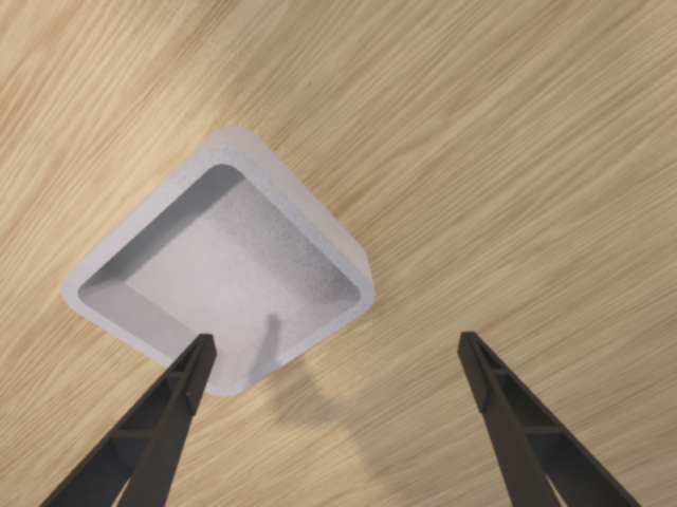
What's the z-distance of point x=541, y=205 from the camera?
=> 8.1 inches
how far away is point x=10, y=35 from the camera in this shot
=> 6 inches
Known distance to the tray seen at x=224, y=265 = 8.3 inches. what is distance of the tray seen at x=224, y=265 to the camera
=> 8.3 inches
